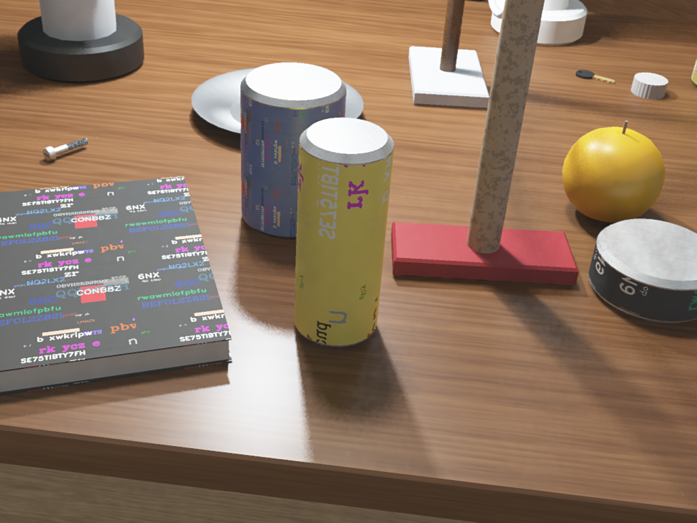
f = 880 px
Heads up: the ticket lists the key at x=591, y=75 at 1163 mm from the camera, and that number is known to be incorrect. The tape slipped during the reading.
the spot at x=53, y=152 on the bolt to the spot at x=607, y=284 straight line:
446 mm
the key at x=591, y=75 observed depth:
944 mm
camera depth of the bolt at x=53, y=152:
716 mm
